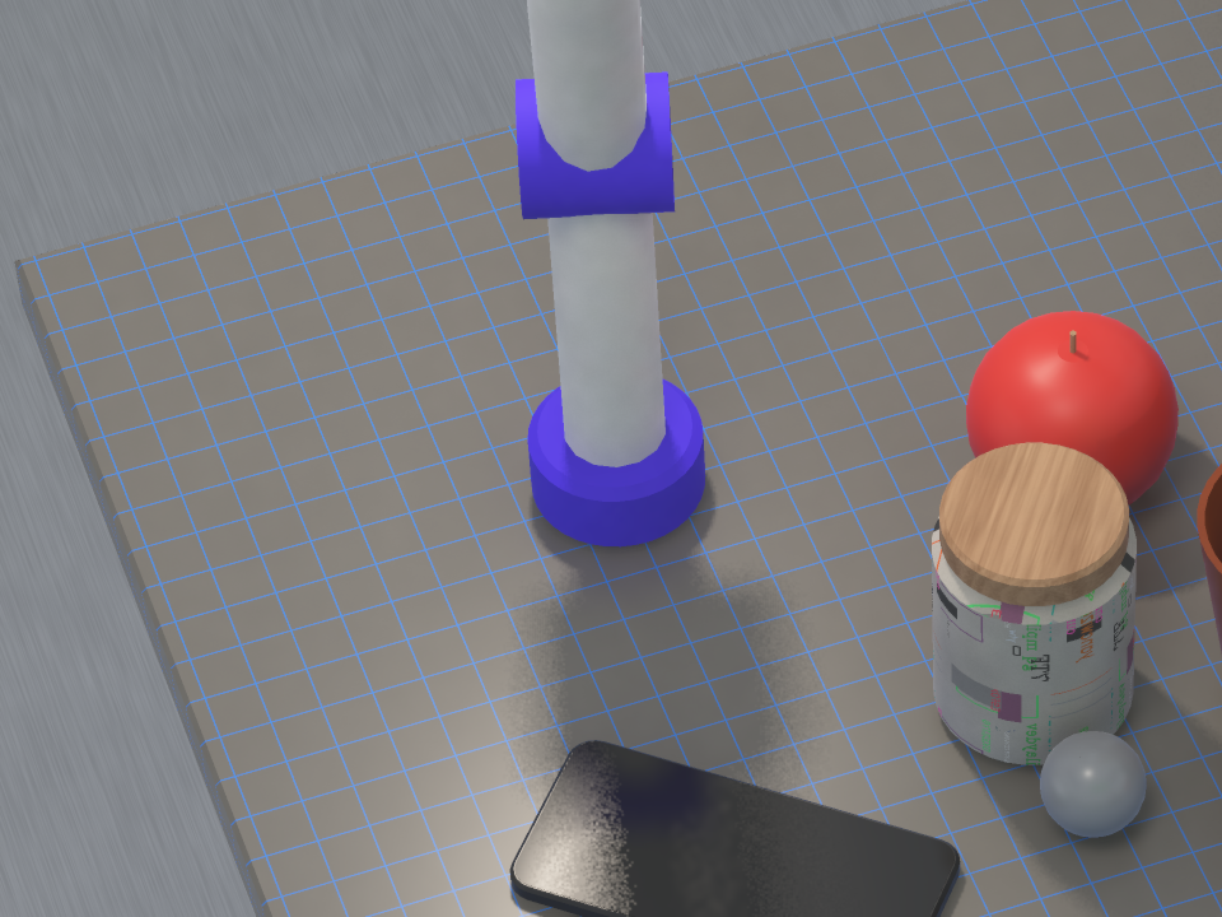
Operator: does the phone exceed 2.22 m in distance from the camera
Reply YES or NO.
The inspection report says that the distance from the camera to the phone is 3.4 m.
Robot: YES
